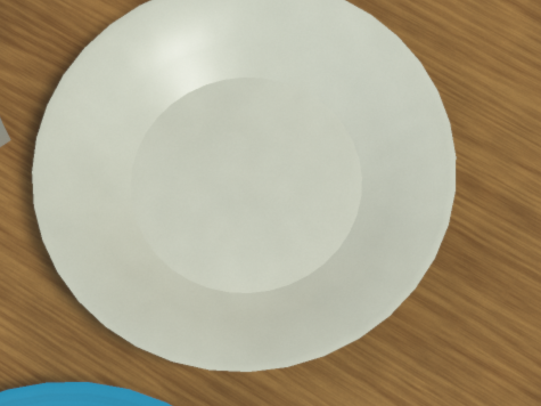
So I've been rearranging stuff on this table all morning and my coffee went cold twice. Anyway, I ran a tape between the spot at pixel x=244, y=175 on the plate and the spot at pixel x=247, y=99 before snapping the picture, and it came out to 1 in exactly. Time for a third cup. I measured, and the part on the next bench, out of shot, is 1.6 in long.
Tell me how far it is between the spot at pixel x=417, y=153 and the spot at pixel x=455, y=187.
0.7 in
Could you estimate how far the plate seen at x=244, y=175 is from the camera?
The depth is 17.8 in.
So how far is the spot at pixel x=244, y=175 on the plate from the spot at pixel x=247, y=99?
No need to estimate: it's 1 in.
